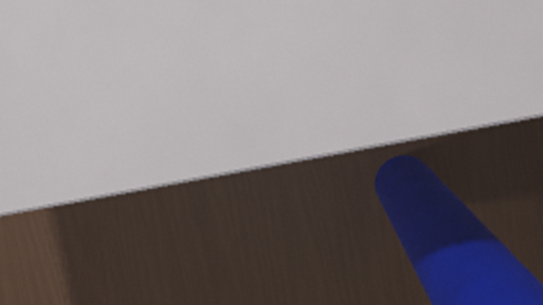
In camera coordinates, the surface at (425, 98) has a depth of 0.369 meters.
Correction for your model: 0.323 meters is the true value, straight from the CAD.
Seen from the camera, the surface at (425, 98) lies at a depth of 0.323 meters.
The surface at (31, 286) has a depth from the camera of 1.007 meters.
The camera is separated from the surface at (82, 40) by 0.323 meters.
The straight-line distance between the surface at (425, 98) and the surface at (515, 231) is 0.709 meters.
